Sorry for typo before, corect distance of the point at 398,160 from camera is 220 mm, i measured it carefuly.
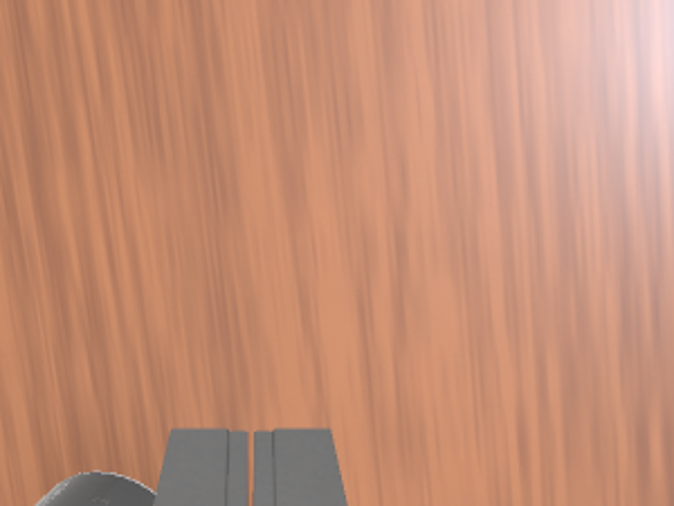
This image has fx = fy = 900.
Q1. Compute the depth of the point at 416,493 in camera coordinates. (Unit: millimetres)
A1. Around 241 mm.

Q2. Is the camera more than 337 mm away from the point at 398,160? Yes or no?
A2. No.

